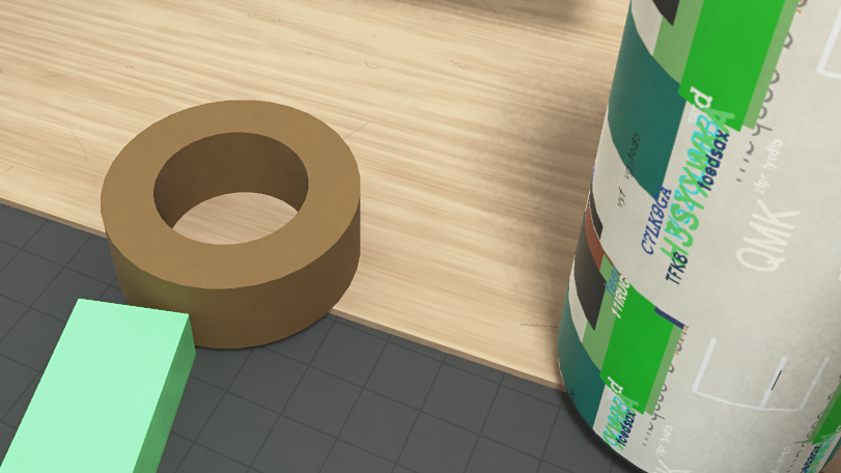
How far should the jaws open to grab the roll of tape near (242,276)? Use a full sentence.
Measured across, the roll of tape near (242,276) comes to 0.051 m.
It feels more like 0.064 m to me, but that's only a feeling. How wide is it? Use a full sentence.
Edge to edge, the roll of tape near (242,276) spans 0.051 m.
